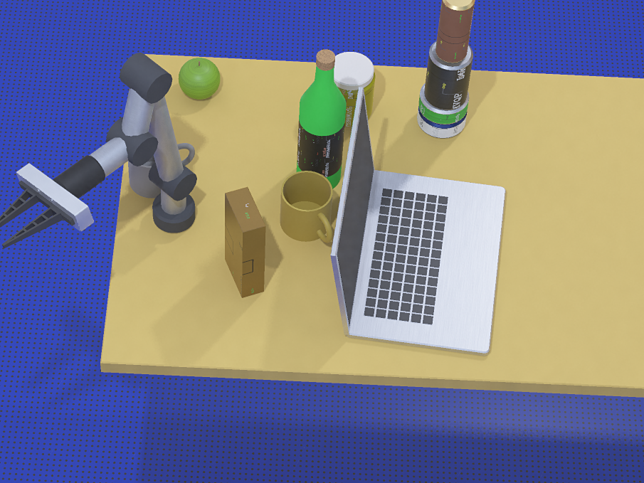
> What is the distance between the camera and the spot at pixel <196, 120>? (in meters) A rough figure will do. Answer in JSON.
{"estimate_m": 3.4}
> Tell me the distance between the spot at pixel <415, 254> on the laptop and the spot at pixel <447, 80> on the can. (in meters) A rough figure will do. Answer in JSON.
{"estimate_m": 0.3}
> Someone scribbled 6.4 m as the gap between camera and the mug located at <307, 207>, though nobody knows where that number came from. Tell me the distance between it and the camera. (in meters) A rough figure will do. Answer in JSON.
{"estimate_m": 3.2}
